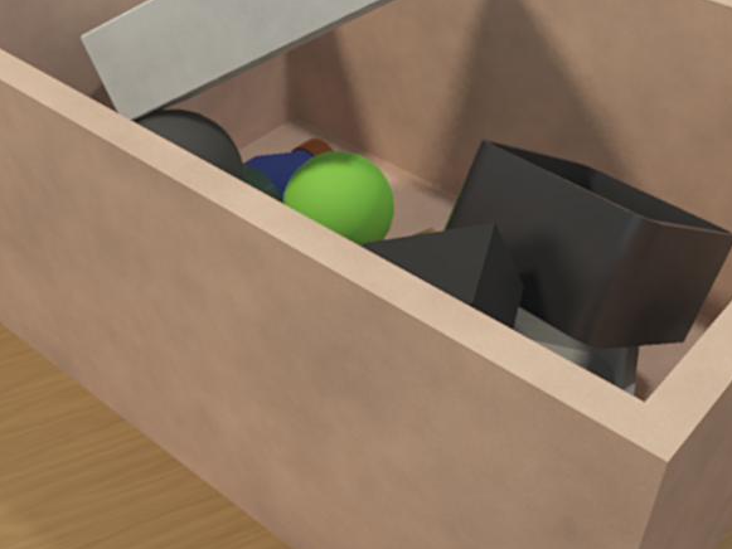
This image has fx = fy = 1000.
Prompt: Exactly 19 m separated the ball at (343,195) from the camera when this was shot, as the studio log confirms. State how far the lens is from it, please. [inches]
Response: 19 m can't be right. It looks like about 19in.

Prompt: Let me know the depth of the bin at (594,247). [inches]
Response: It's about 14.5in away.

